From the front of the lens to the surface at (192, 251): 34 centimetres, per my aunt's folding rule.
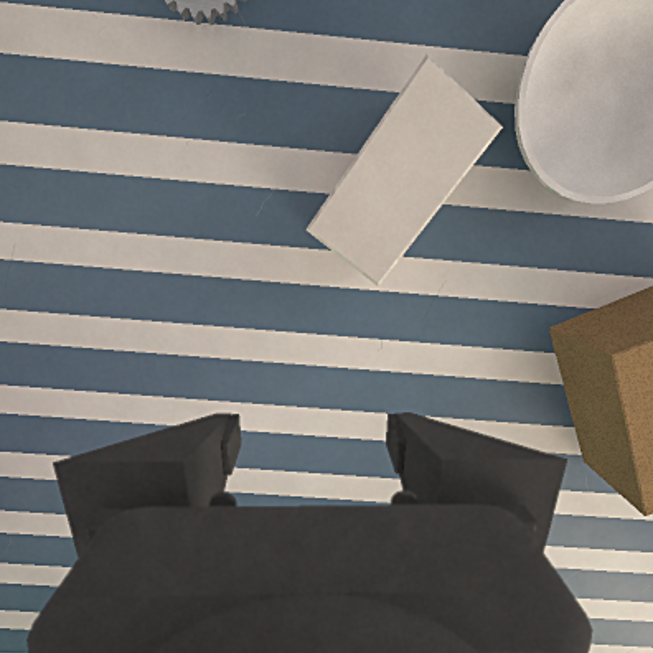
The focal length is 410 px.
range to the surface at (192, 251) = 34 centimetres
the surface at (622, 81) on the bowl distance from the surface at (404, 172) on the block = 19 centimetres
